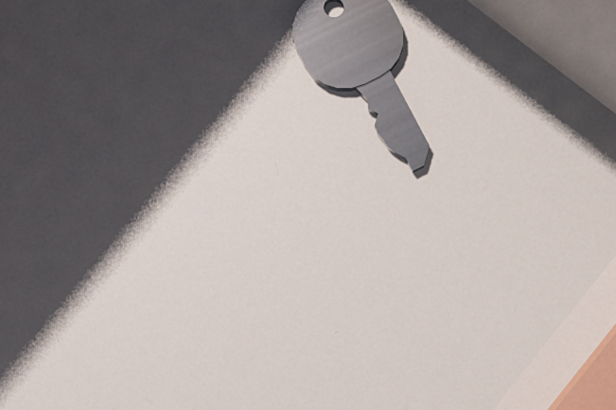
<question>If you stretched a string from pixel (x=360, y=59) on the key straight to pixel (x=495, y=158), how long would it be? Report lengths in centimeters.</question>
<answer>3.3 cm</answer>
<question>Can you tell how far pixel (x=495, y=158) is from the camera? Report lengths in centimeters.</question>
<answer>64.8 cm</answer>
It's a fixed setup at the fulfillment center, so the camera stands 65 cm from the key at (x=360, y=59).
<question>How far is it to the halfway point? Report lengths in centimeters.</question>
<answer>32.5 cm</answer>
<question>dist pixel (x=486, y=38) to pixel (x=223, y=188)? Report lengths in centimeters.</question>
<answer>6 cm</answer>
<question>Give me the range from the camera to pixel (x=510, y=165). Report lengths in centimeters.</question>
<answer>64.8 cm</answer>
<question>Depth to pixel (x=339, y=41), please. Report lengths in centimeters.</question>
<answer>65.1 cm</answer>
